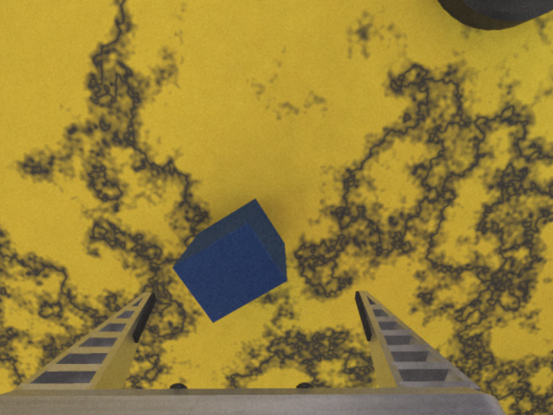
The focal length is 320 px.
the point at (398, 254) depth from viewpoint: 226 mm
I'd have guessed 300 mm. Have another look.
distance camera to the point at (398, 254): 226 mm
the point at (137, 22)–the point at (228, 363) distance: 243 mm
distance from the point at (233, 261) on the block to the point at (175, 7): 154 mm
